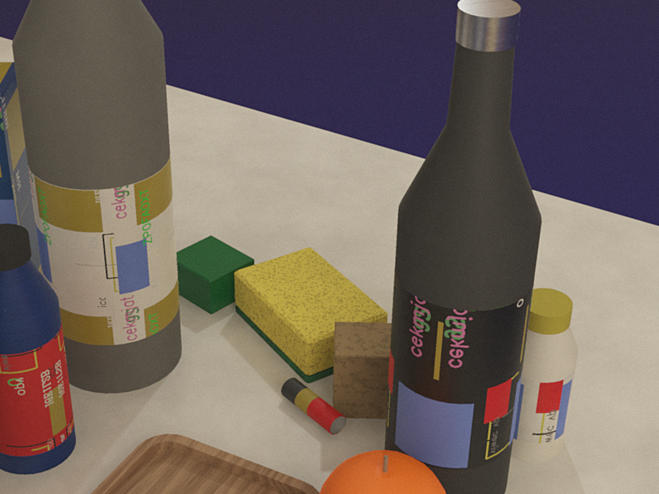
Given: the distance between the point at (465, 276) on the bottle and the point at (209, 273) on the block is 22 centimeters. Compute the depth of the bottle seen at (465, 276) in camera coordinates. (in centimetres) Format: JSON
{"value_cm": 44}
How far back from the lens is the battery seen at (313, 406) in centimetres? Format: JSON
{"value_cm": 55}
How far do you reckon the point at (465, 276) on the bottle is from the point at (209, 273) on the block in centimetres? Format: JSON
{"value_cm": 22}
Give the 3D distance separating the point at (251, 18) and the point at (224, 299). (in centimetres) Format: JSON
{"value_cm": 177}
